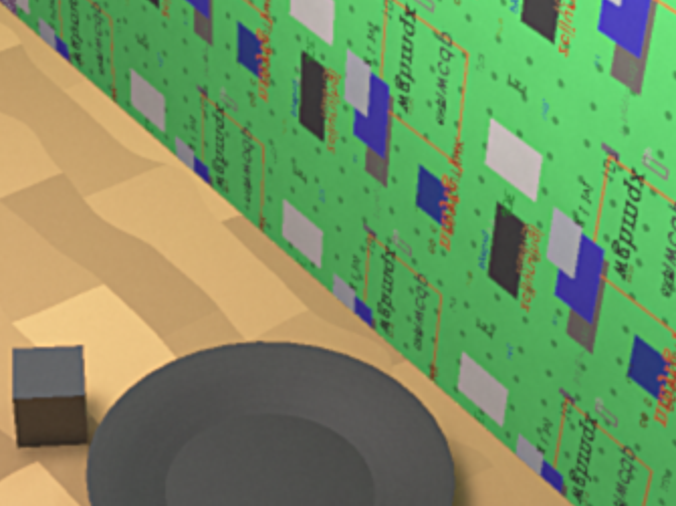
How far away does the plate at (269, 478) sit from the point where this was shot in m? Around 1.3m.
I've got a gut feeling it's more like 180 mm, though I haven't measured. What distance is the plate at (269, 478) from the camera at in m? Around 1.3m.
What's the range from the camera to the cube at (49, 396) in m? Around 1.28m.
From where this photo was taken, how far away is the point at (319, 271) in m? Around 2.15m.
